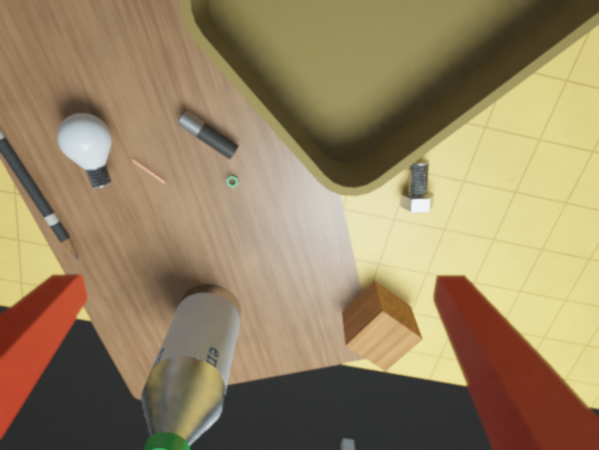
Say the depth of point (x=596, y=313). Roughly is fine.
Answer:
The camera is separated from point (x=596, y=313) by 18 inches.
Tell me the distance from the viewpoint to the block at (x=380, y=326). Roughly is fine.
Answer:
Measured from the camera, the block at (x=380, y=326) is 15 inches away.
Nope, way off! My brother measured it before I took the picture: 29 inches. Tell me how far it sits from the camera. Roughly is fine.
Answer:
Seen from the camera, the block at (x=380, y=326) lies at a depth of 29 inches.
